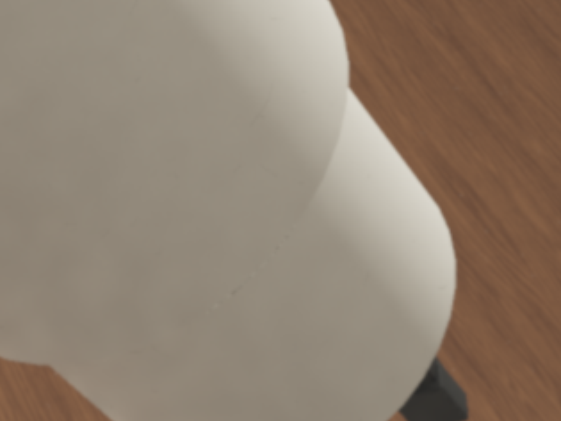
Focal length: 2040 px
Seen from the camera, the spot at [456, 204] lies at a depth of 236.1 cm.
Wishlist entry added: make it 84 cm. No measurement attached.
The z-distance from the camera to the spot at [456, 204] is 236.1 cm.
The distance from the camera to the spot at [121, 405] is 31.2 cm.
